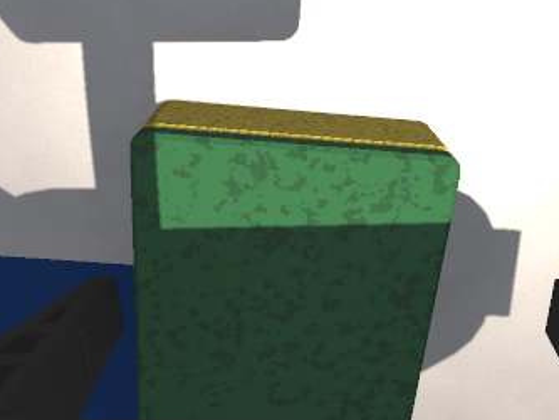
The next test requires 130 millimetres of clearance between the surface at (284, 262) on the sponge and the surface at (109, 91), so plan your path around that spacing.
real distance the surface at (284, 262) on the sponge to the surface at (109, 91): 60 millimetres
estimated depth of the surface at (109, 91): 148 millimetres
